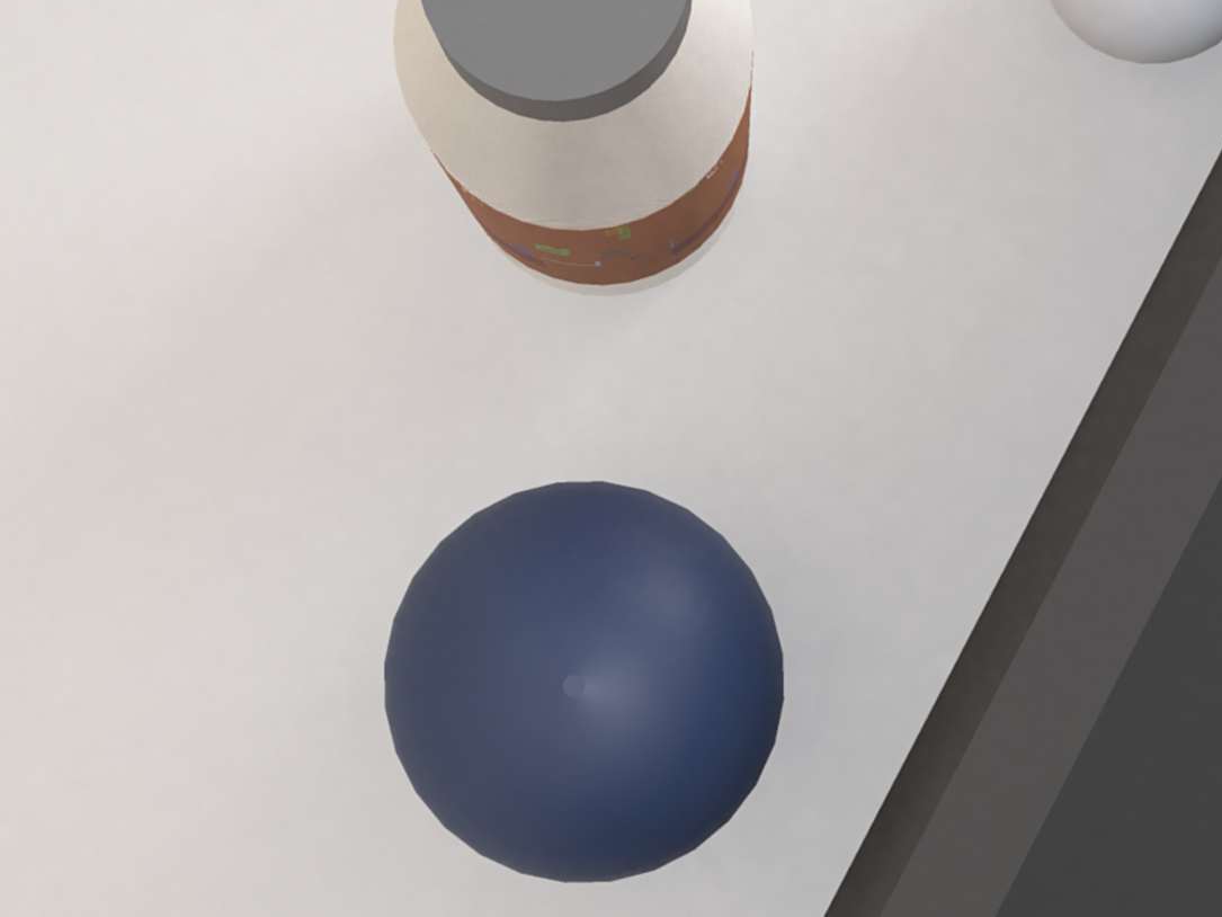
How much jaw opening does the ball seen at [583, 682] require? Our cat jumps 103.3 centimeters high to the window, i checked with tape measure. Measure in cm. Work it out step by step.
Depth: about 37.8 cm
Opposite edges: (384, 682), (783, 682)
Apparent size = 783 - 384 = 399 px
Focal length: about 2730 px
Actual size = depth * apparent size / focal length = 37.8 * 399 / 2730 = 5.5 cm
